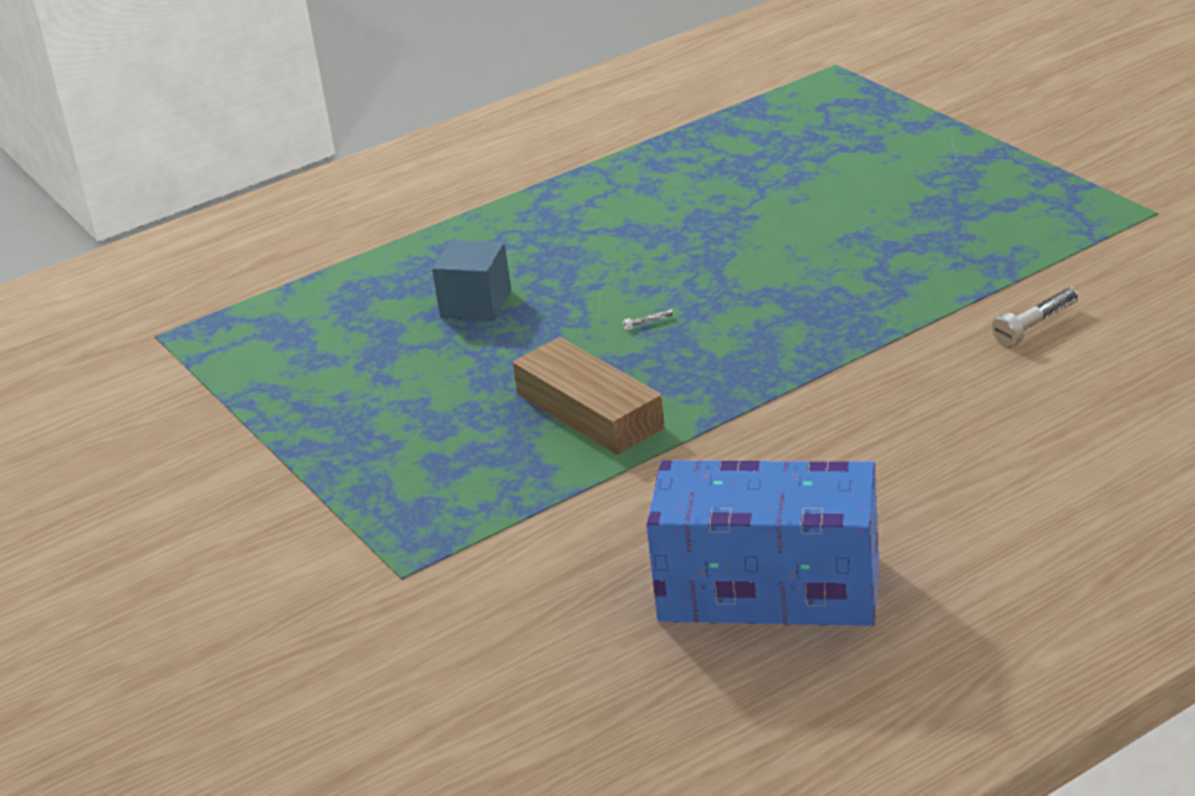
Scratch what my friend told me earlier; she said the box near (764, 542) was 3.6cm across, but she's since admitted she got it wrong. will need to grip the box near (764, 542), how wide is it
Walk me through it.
Depth ~ 115.4 cm
Endpoints: (649, 542), (877, 542)
Span in the image = 877 - 649 = 228 px
Focal length ~ 2060 px
Physical span = depth * span in the image / focal length = 115.4 * 228 / 2060 = 12.8 cm
